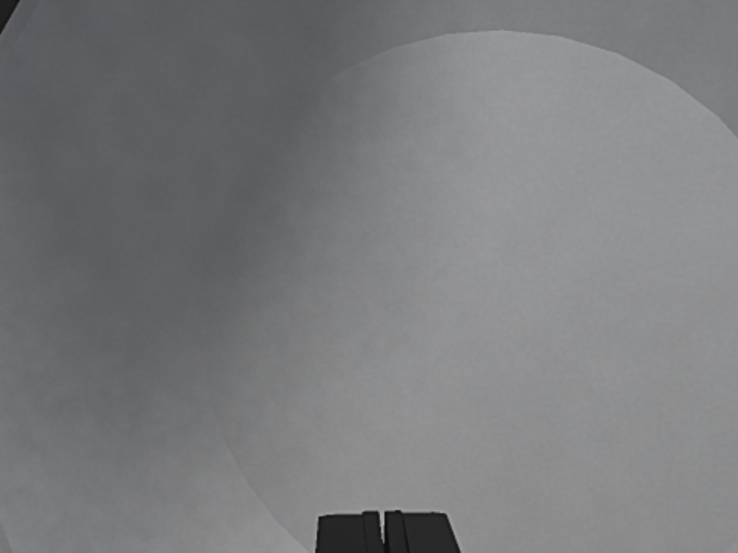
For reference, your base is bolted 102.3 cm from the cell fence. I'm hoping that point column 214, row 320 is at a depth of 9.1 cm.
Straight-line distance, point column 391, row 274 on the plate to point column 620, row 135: 4.1 cm.
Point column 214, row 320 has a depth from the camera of 14.3 cm.
